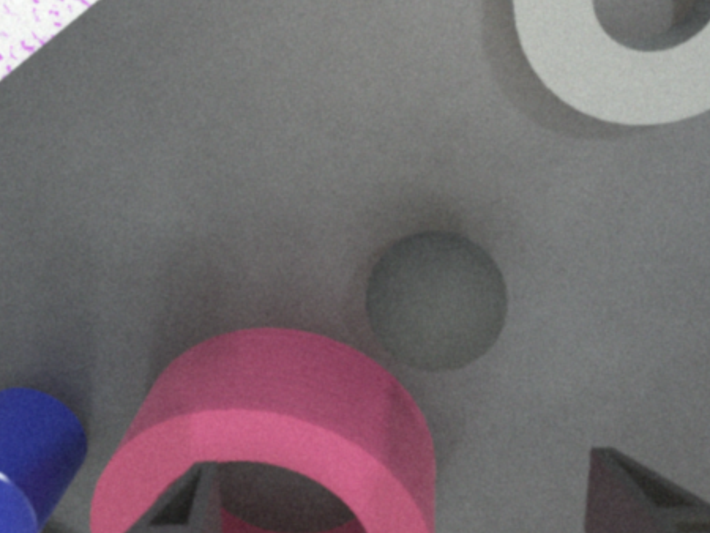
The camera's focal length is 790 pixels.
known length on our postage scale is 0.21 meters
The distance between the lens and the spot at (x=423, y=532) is 0.246 meters.
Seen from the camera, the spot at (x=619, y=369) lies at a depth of 0.27 meters.
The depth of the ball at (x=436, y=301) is 0.22 meters.
